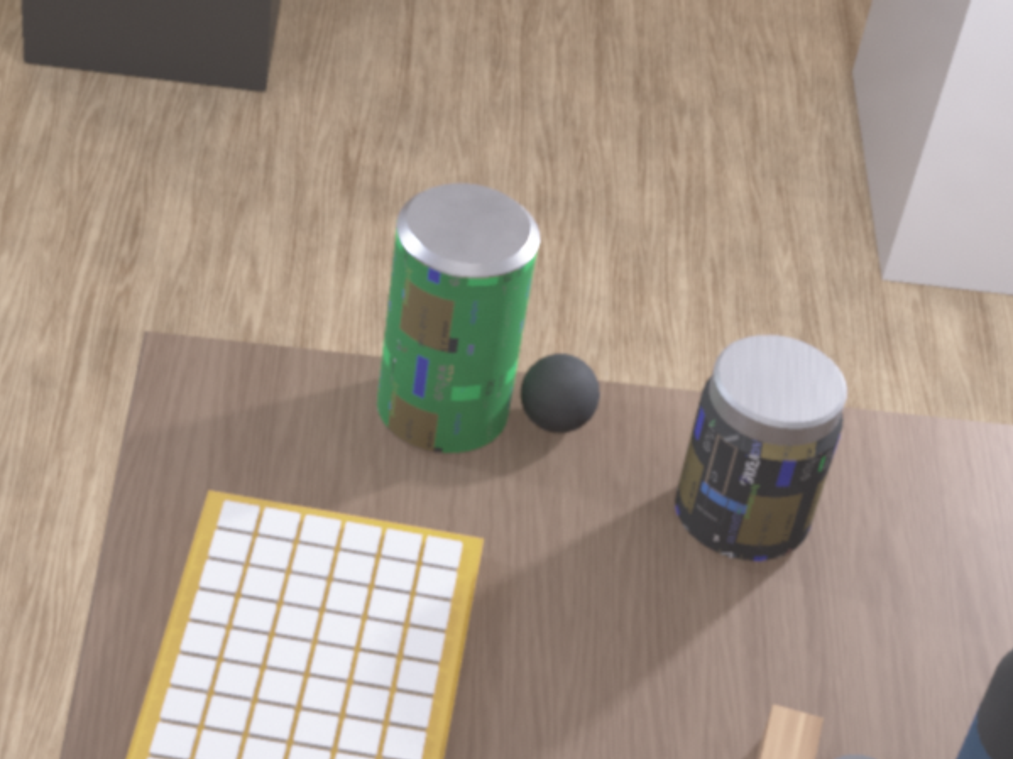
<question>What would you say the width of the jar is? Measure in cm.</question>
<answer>6.6 centimetres</answer>
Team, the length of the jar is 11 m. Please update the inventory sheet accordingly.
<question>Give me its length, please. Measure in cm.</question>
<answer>That 11 m doesn't fit this picture. I'd estimate 10.8 centimetres.</answer>
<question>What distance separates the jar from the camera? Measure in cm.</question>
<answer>103 centimetres</answer>
